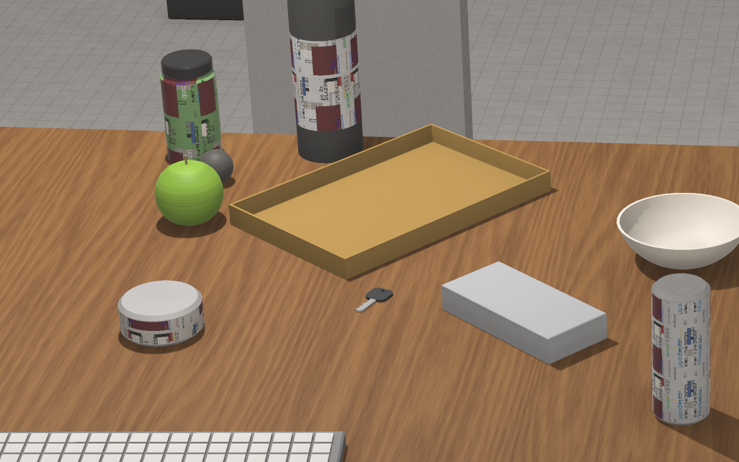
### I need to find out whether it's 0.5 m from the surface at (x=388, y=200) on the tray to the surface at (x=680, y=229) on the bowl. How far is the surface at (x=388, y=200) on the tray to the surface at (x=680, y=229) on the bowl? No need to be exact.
roughly 0.3 m

